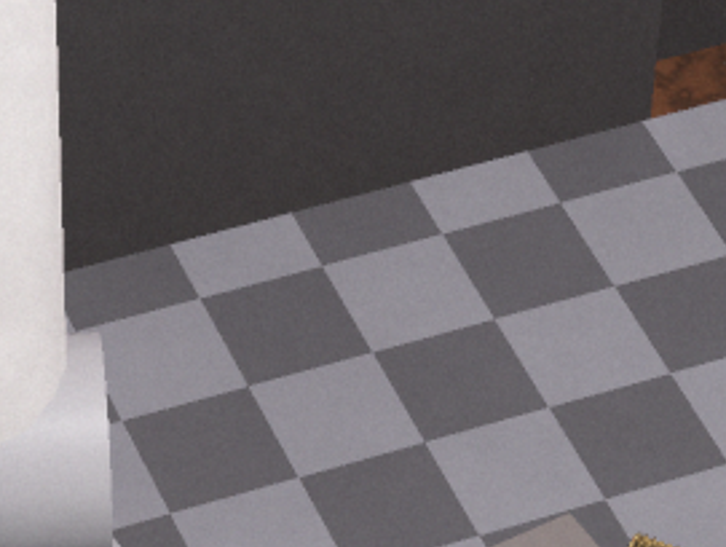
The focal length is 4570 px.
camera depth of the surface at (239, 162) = 2.86 metres
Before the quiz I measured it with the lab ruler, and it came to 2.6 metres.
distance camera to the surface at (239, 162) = 2.6 metres
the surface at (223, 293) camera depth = 1.86 metres
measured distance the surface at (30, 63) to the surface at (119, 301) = 0.33 metres
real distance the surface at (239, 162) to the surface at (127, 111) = 0.09 metres
